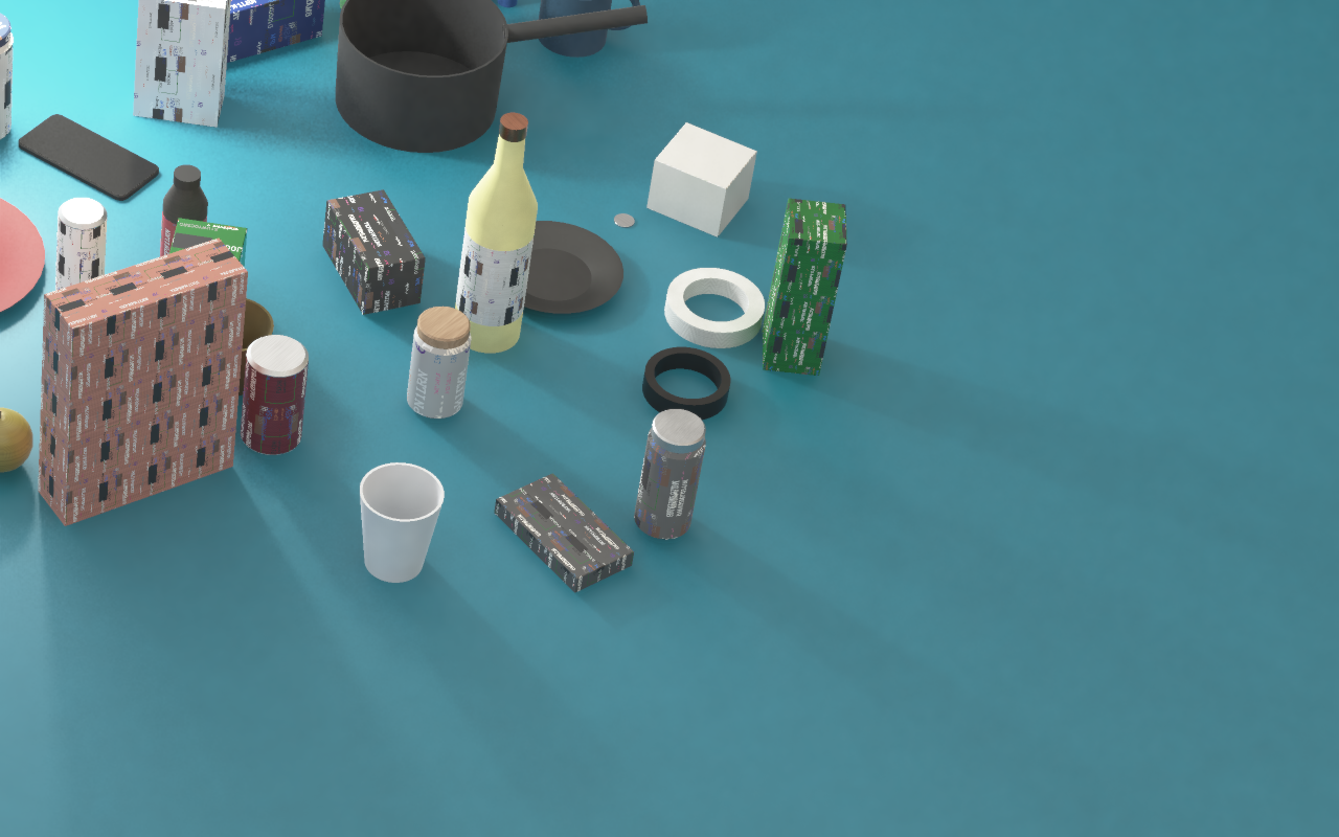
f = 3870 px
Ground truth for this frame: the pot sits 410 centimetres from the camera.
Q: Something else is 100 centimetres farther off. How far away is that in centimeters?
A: 510 centimetres.
